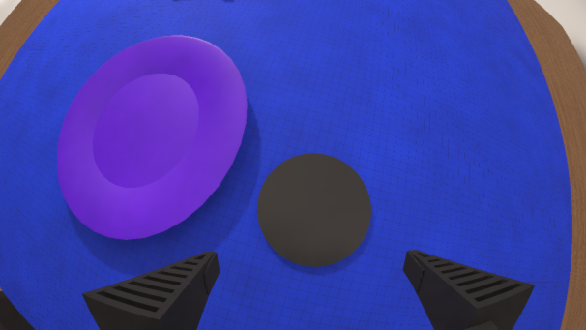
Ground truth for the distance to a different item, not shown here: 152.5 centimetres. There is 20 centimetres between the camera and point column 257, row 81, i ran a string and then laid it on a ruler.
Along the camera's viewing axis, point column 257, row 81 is 20 centimetres out.
